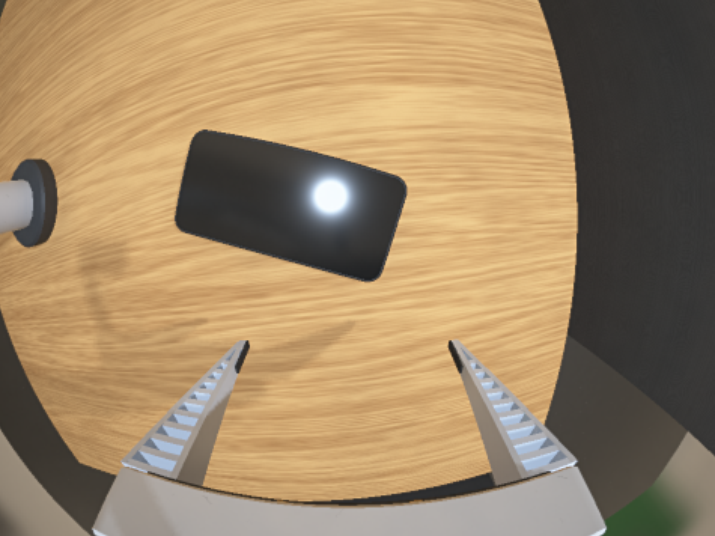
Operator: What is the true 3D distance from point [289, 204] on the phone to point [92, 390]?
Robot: ~322 millimetres.
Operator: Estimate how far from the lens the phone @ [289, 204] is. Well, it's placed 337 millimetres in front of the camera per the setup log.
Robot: 337 millimetres.
